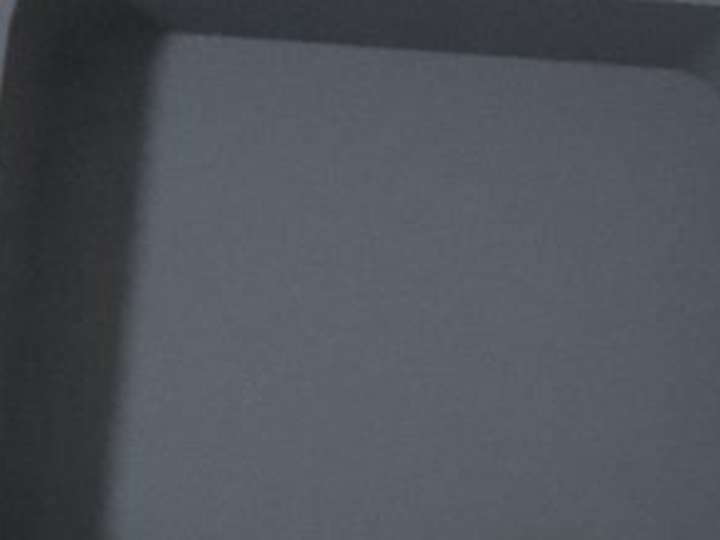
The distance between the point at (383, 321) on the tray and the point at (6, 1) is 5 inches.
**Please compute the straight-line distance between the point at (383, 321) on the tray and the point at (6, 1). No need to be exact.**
5 inches.

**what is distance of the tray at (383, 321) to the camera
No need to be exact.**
10 inches.

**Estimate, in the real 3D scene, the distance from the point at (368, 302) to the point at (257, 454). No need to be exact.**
2 inches.

